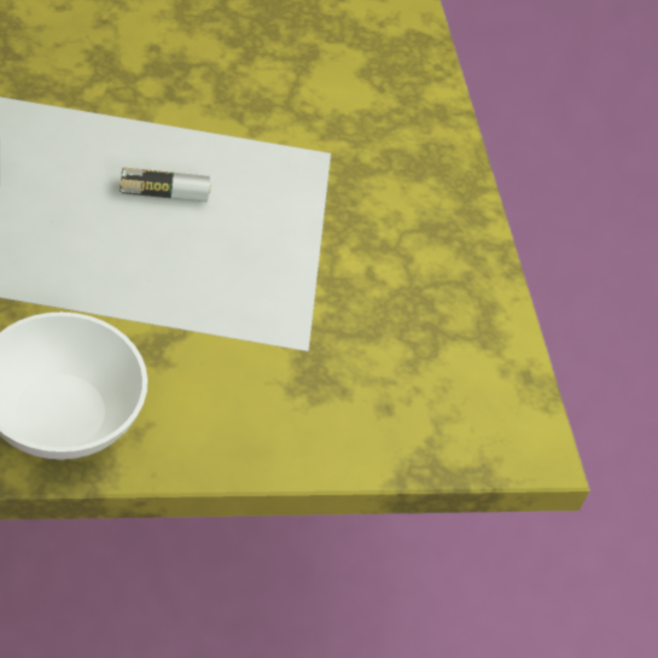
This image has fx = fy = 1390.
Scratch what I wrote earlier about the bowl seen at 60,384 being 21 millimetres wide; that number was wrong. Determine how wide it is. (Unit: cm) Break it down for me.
Depth: about 94.8 cm
Edges: (5, 439), (116, 328)
Size in the image = sqrt((116 - 5)^2 + (439 - 328)^2) = 157 px
Physical size = depth * size in the image / focal length = 94.8 * 157 / 1390 = 10.7 cm
